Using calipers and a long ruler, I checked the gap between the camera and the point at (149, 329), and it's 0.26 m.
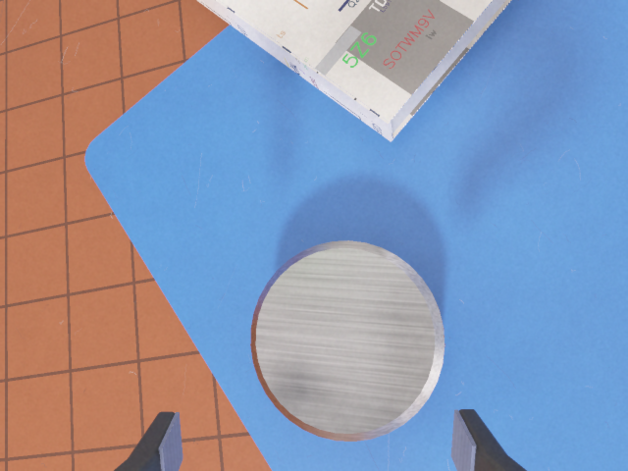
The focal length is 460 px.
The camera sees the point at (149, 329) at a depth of 0.26 m.
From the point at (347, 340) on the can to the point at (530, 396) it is 0.09 m.
